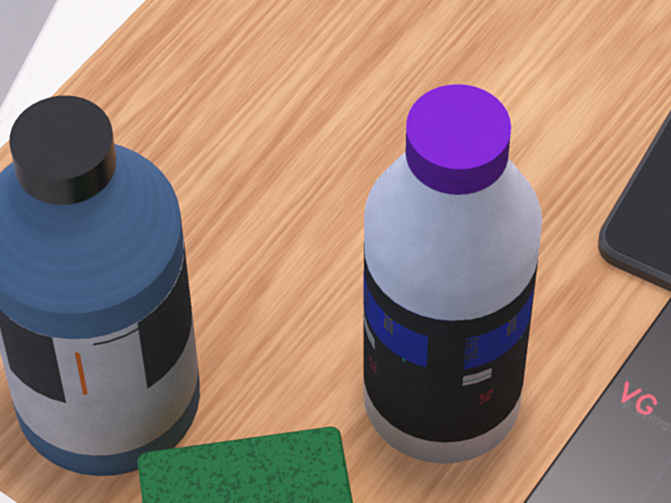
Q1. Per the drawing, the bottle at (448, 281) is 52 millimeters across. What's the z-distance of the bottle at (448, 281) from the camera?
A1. Roughly 676 millimeters

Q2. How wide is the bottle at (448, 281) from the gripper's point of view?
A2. 52 millimeters

